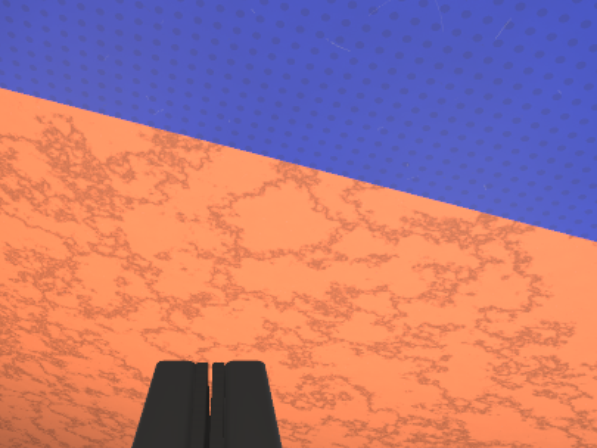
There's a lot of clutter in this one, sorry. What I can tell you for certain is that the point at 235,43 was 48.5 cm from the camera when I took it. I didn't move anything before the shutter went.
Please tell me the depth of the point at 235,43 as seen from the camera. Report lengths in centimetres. 48.5 cm
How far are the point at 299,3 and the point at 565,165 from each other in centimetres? 24.8 cm
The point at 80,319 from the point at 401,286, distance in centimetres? 163.6 cm
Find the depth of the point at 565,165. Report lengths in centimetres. 53.9 cm
